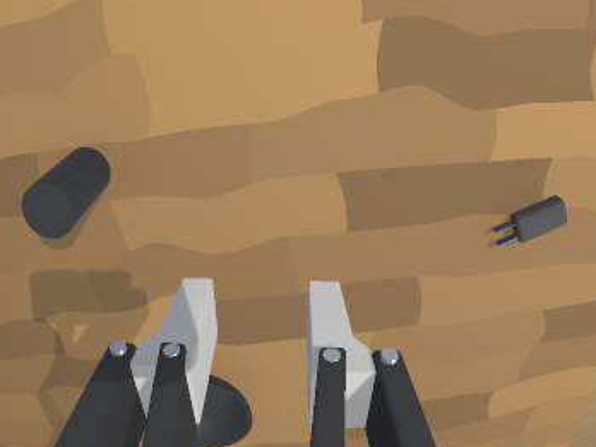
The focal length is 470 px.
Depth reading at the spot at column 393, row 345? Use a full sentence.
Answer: Along the camera's viewing axis, the spot at column 393, row 345 is 38.6 centimetres out.
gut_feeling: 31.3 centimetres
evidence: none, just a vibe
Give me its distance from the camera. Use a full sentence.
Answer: Measured from the camera, the spot at column 393, row 345 is 38.6 centimetres away.
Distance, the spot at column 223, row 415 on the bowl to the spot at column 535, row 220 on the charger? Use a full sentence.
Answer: As the crow flies, the spot at column 223, row 415 on the bowl to the spot at column 535, row 220 on the charger is 32.5 centimetres.
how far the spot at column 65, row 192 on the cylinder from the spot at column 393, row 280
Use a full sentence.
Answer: Measured point to point, the spot at column 65, row 192 on the cylinder and the spot at column 393, row 280 are 24.3 centimetres apart.
